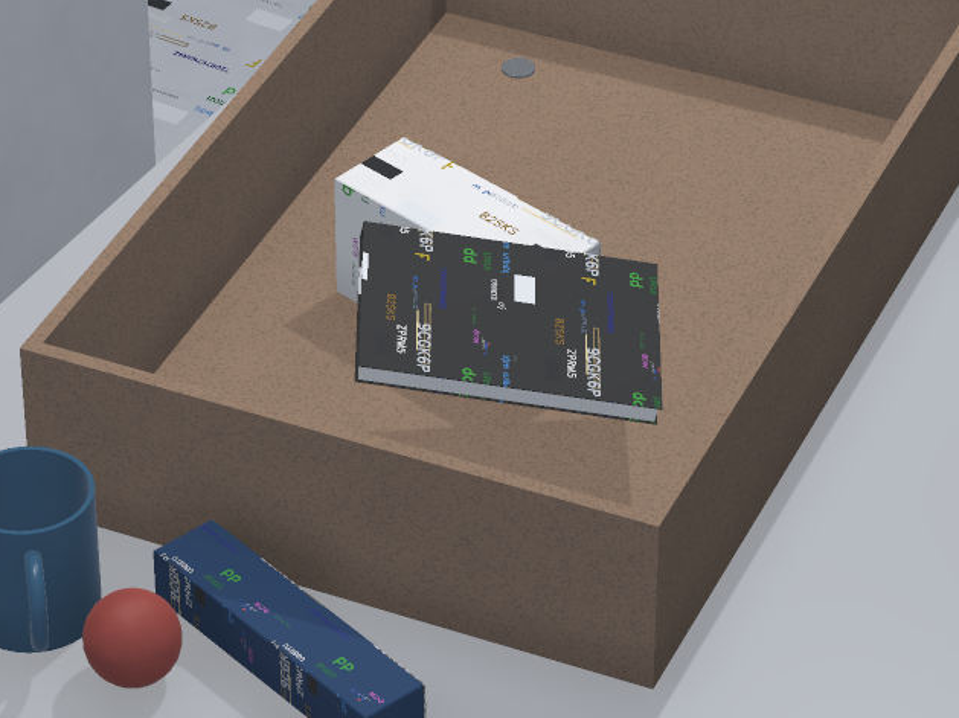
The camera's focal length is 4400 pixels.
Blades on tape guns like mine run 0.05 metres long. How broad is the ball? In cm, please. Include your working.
Depth ≈ 248.0 cm
Endpoints: (83, 638), (182, 638)
Apparent span = 182 - 83 = 99 px
Actual span = depth * apparent span / focal length = 248.0 * 99 / 4400 = 5.6 cm
